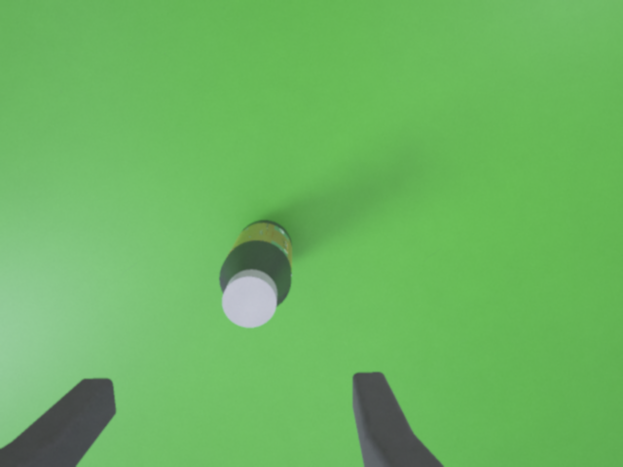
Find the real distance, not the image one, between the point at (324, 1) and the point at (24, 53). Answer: ~23.1 centimeters.
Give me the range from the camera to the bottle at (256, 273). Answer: ~23 centimeters.
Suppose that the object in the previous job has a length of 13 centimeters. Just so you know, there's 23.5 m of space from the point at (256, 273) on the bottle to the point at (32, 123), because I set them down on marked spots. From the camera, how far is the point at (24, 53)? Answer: ~30.9 centimeters.
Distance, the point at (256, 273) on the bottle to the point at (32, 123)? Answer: It looks closer to 23.5 centimeters, so I'd double-check that 23.5 m.
